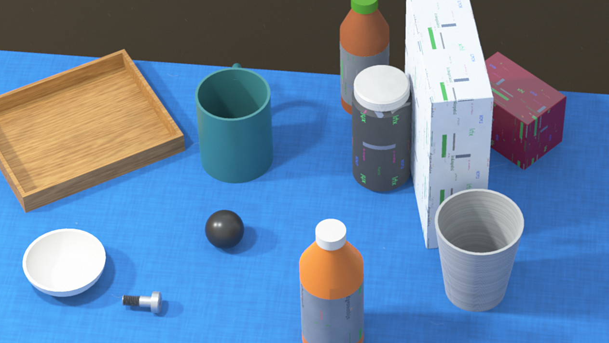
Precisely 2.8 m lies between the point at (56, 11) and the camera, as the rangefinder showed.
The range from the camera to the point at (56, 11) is 2.8 m.
